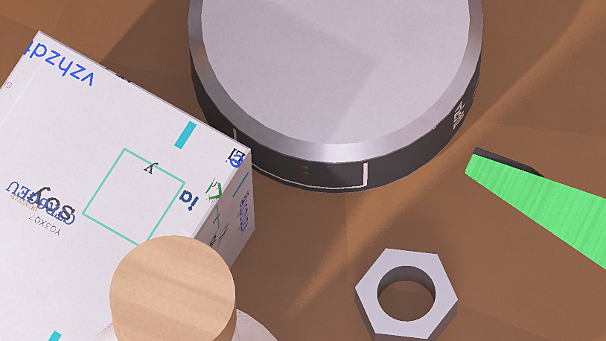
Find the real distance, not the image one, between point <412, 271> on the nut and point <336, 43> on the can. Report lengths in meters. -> 0.07 metres
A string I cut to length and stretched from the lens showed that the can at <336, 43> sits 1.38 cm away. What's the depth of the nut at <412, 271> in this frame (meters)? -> 1.38 metres
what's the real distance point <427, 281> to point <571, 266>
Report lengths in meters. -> 0.04 metres
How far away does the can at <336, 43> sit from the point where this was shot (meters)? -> 1.38 cm can't be right. It looks like about 1.38 metres.
